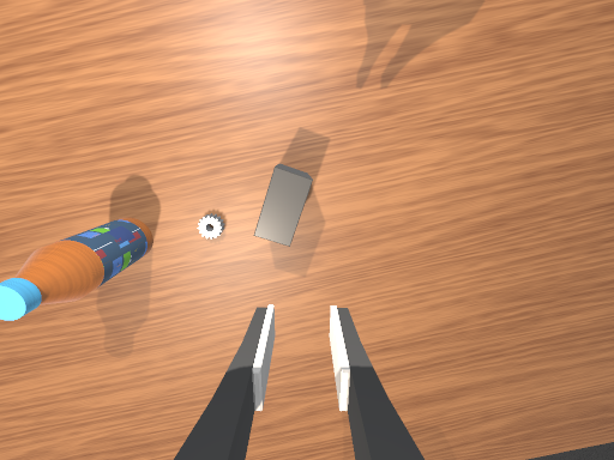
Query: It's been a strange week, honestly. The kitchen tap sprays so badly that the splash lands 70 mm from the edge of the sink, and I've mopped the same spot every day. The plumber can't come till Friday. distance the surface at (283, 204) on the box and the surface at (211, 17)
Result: I'd say 228 mm.
